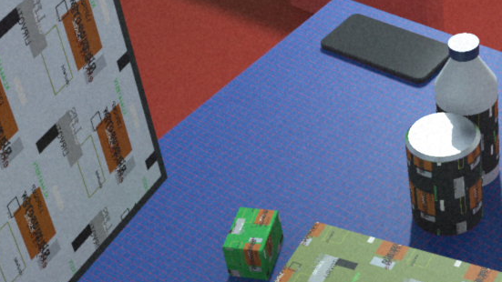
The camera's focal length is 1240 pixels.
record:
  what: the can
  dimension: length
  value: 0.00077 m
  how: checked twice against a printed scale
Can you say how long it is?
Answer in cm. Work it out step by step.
0.00077 m can't be right, so I'll go by the picture.
Distance from the camera ≈ 126.2 cm
Edge pixels: (441, 113), (447, 234)
Size in the image = √((447 - 441)² + (234 - 113)²) = 121 px
Physical size = distance from the camera × size in the image / focal length = 126.2 × 121 / 1240 = 12.3 cm
